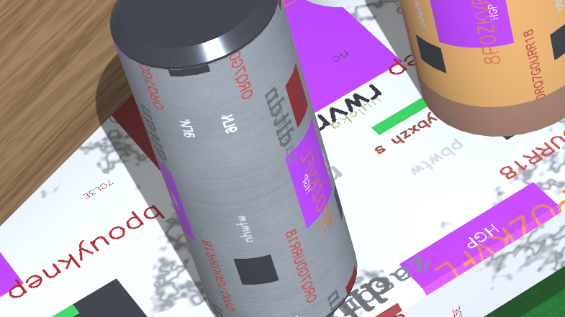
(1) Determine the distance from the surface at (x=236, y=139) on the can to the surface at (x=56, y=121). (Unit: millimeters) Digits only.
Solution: 159
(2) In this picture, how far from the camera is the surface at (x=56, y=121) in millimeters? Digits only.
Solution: 845
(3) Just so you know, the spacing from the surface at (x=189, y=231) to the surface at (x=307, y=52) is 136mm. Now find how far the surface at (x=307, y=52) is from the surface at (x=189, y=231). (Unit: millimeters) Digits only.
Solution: 136
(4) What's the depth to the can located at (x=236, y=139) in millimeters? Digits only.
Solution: 654
